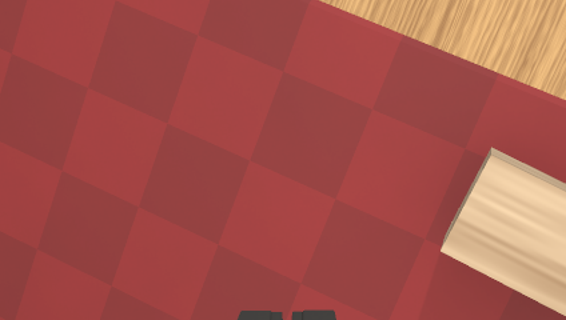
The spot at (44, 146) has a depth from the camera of 23.3 cm.
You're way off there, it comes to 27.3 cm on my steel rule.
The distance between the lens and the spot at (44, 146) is 27.3 cm.
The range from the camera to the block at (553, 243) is 19.8 cm.
